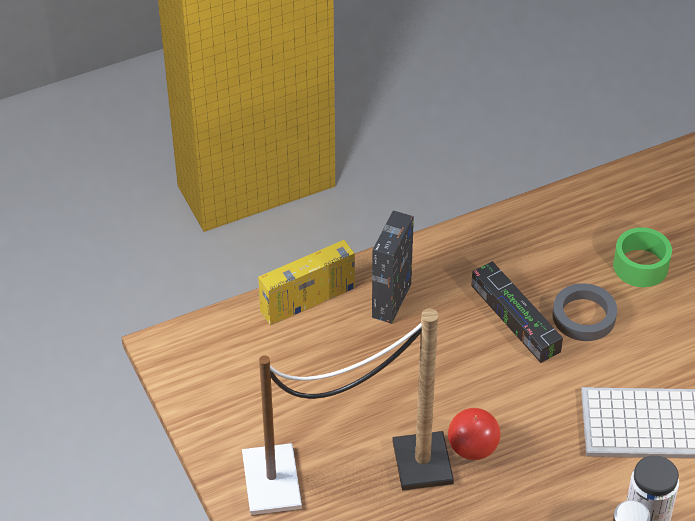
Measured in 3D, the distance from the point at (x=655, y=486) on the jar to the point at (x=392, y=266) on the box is 0.57 m.
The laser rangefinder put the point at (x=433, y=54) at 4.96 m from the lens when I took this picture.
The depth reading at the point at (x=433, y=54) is 4.96 m.
